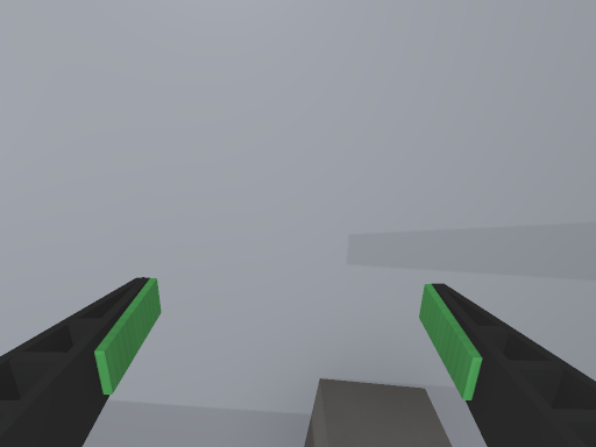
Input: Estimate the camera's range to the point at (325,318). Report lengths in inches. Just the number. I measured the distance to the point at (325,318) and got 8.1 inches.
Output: 8.1
